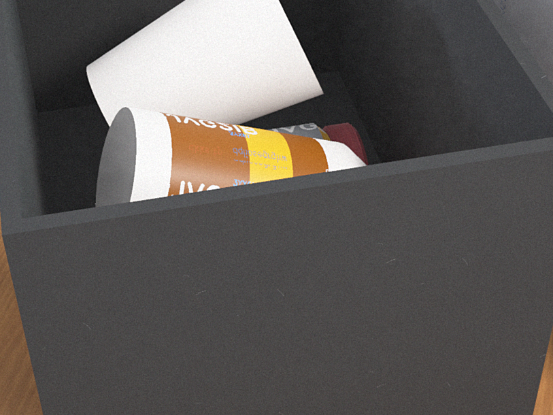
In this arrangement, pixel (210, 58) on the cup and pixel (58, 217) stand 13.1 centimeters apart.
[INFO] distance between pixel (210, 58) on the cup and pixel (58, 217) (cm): 13.1
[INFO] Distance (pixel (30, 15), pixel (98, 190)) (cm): 13.3
